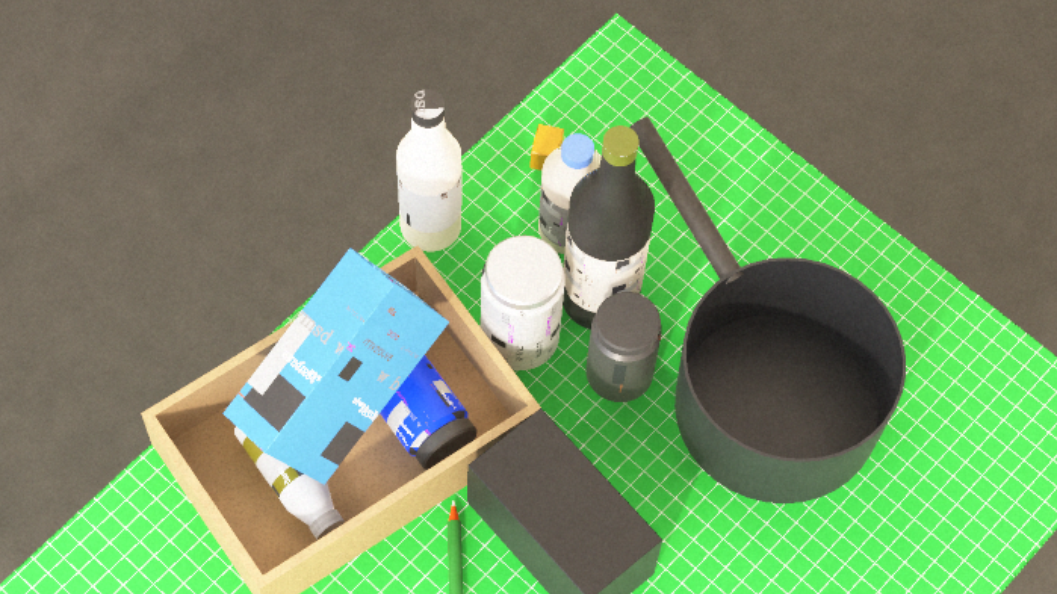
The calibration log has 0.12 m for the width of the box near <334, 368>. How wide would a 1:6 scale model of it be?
0.02 m.

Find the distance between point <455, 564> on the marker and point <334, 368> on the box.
0.25 m.

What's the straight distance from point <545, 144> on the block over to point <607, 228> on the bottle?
0.27 m.

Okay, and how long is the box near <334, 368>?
0.2 m.

